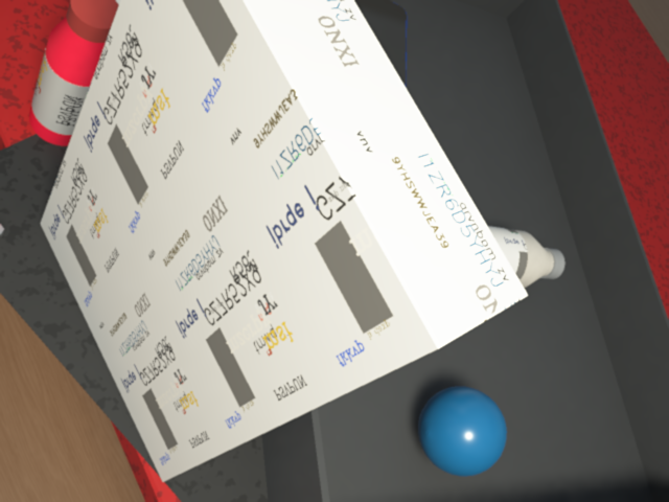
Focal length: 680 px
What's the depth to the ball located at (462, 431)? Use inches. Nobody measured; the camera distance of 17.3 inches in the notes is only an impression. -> 19.3 inches.
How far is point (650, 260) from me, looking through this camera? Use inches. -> 32.1 inches.
